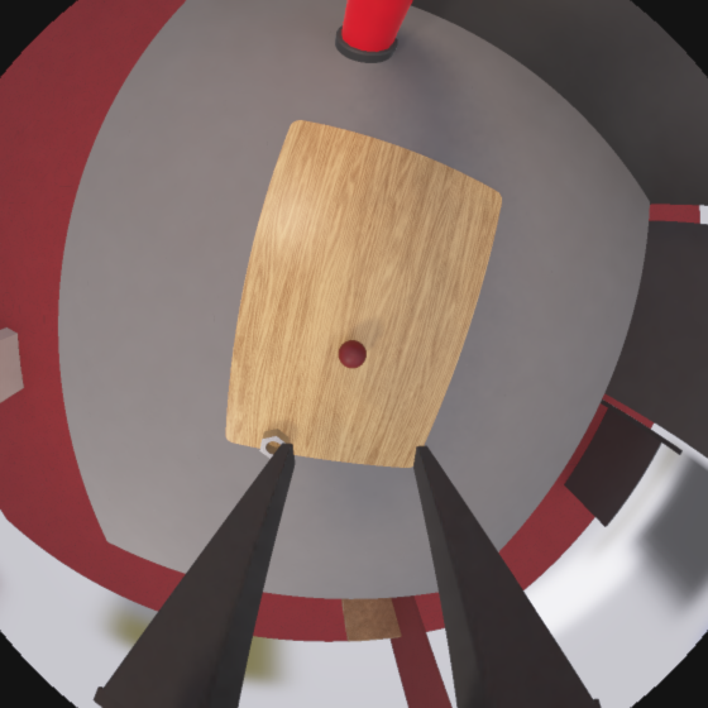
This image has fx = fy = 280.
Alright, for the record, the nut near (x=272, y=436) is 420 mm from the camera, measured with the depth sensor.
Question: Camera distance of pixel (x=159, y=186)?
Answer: 298 mm.

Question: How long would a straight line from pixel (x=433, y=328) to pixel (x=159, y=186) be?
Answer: I get 488 mm.

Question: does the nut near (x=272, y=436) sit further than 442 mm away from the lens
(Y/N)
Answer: N

